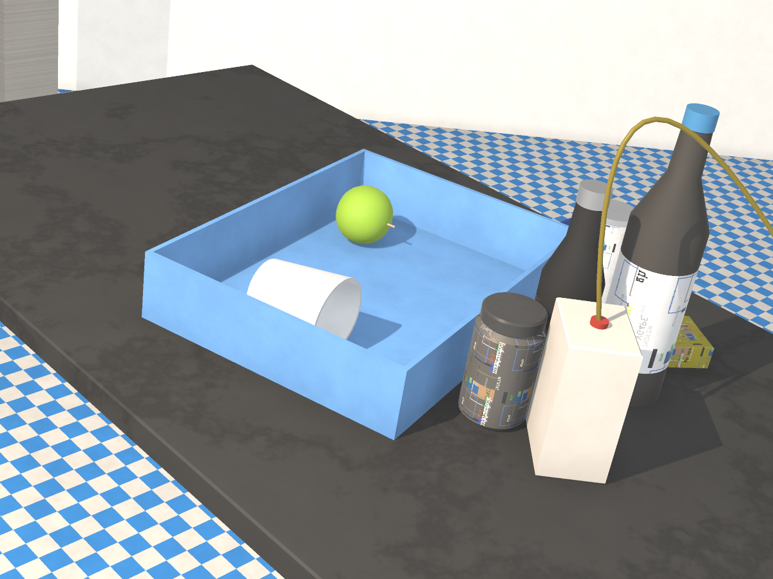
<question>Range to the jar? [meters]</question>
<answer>~1.038 m.</answer>
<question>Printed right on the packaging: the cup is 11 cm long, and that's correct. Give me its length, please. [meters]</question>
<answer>0.11 m.</answer>
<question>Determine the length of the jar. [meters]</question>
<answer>~0.128 m.</answer>
